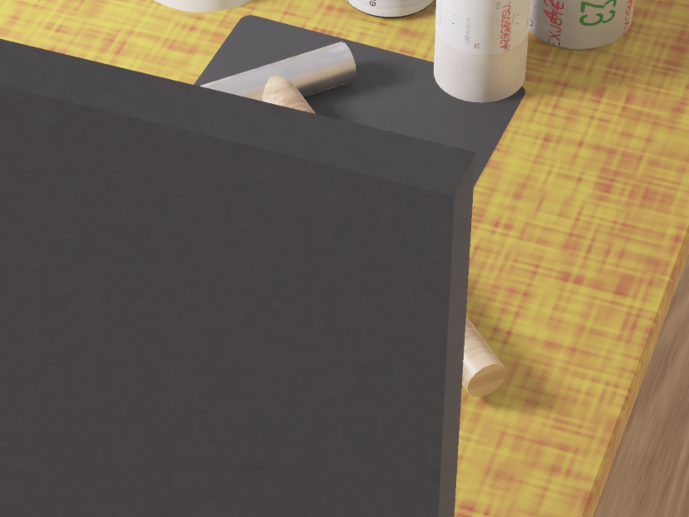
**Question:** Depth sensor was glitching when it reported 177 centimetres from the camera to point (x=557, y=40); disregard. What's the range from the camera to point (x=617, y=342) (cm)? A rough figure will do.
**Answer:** 133 centimetres

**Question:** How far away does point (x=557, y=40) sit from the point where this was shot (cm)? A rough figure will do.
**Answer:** 152 centimetres

